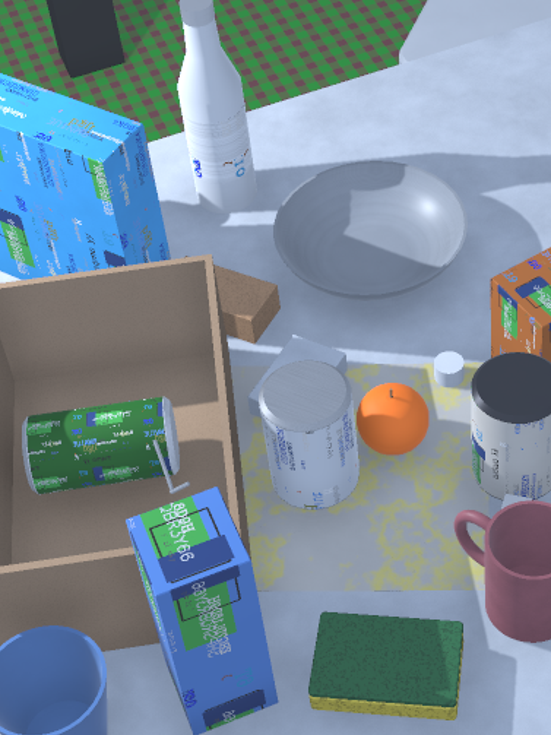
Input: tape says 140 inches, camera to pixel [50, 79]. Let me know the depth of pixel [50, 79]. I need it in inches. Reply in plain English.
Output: Relative to the camera, pixel [50, 79] sits at a depth of 140 inches.
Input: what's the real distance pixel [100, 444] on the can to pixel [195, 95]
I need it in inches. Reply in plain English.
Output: The distance from pixel [100, 444] on the can to pixel [195, 95] is 15.5 inches.
